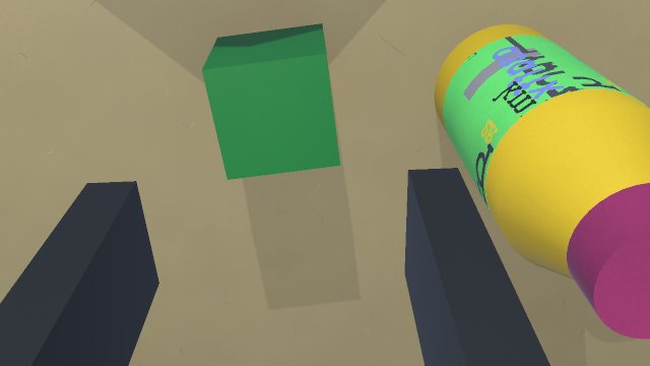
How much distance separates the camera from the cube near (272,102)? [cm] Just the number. 17
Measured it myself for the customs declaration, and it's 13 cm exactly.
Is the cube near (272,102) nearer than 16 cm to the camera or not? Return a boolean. True
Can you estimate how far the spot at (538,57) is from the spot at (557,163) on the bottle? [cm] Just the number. 4
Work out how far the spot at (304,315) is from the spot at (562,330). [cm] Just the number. 9
